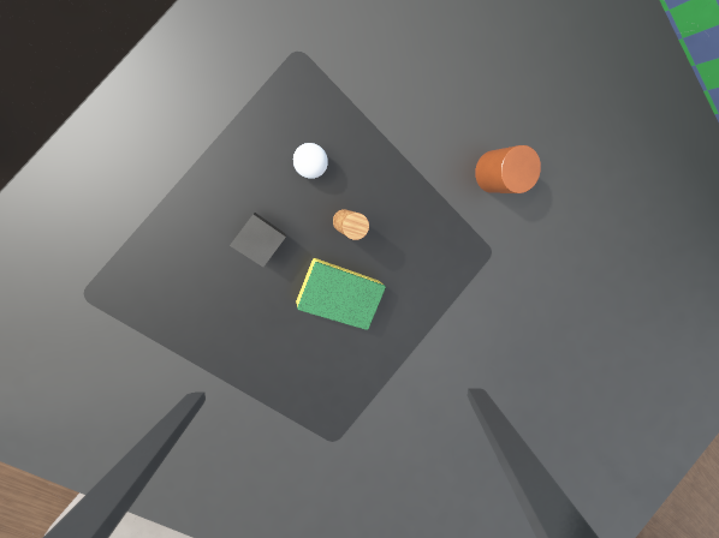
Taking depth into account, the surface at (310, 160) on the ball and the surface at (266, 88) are 0.101 metres apart.
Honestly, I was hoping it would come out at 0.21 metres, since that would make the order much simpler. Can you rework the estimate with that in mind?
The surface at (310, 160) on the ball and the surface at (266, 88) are 0.101 metres apart.
